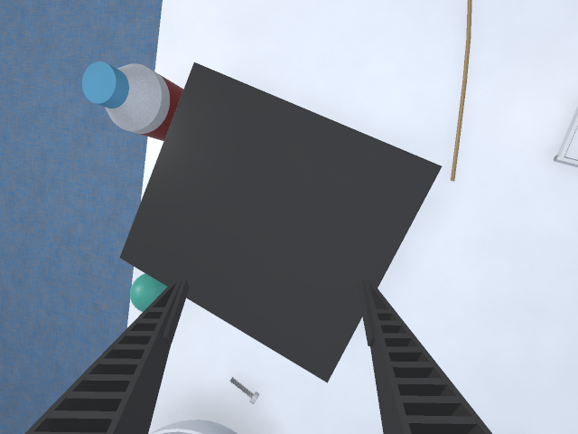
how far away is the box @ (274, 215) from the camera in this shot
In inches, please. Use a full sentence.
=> The range from the camera to the box @ (274, 215) is 9.6 inches.
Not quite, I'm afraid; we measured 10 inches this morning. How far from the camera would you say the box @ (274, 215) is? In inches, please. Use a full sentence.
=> The scene depth at the box @ (274, 215) is 10 inches.
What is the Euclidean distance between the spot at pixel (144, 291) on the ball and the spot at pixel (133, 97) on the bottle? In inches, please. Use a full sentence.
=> From the spot at pixel (144, 291) on the ball to the spot at pixel (133, 97) on the bottle it is 7.5 inches.
